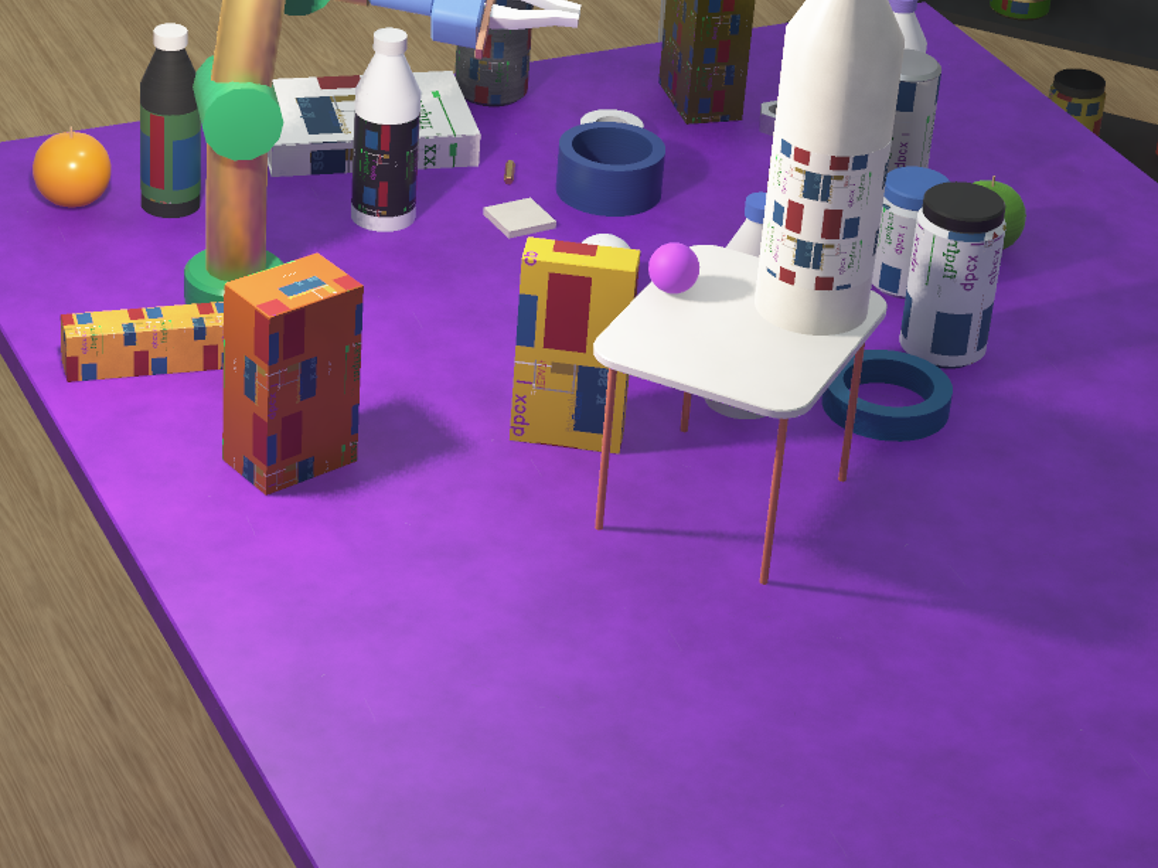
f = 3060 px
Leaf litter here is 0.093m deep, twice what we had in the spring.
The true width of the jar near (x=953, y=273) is 0.07m.
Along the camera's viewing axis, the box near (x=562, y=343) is 2.45m out.
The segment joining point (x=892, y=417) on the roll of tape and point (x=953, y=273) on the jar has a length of 0.15m.
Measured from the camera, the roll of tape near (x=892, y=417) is 2.52m away.
